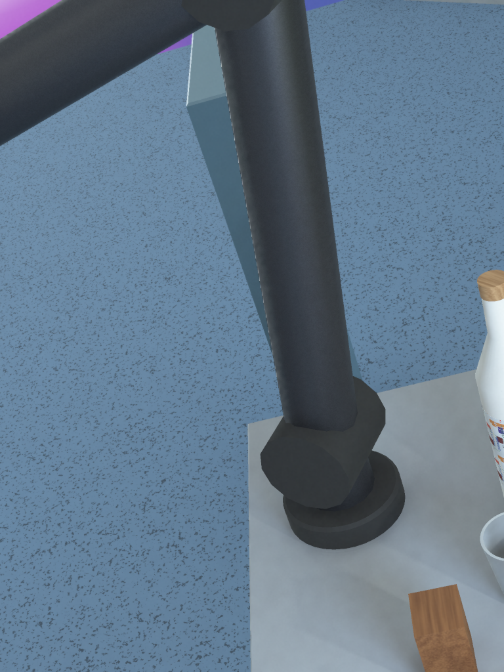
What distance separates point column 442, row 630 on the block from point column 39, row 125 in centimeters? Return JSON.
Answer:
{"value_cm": 444.3}
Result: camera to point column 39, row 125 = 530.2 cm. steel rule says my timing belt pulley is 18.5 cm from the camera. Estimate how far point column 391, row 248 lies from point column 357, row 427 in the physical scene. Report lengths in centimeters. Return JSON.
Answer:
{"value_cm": 234.7}
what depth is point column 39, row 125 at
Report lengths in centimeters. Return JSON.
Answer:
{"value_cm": 530.2}
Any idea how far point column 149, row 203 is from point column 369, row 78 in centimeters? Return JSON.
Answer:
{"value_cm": 101.6}
